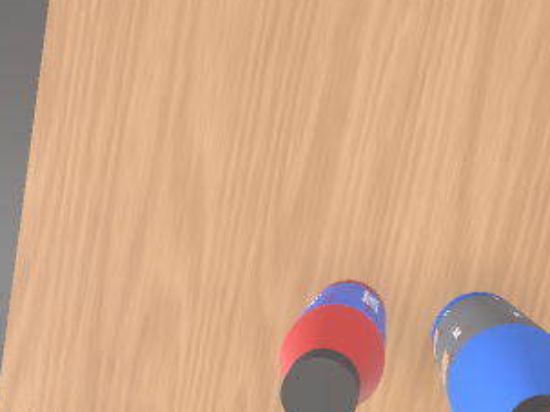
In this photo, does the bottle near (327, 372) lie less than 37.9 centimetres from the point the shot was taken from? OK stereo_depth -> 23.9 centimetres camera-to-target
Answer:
yes
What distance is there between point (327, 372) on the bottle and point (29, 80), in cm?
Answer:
Straight line: 143.8 centimetres.
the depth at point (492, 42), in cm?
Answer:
It's 39.5 centimetres away.
